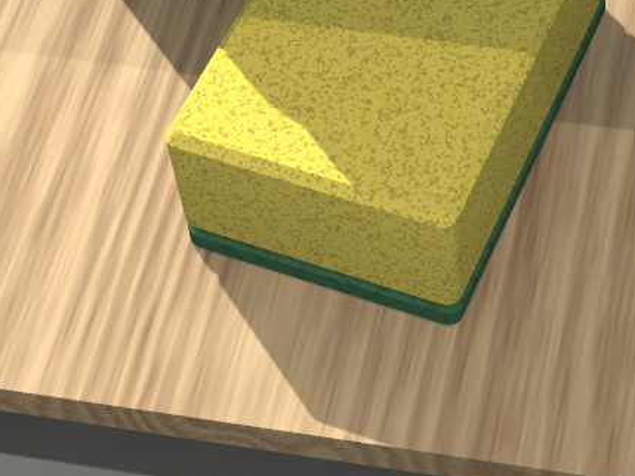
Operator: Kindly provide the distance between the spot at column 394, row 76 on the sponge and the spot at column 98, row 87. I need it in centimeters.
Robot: 8 centimetres.
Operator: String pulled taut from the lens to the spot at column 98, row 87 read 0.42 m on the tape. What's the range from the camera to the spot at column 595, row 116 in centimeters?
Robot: 40.4 centimetres.
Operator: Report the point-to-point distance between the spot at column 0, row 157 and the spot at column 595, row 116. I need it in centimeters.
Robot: 12.5 centimetres.
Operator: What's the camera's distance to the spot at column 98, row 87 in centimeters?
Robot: 42 centimetres.
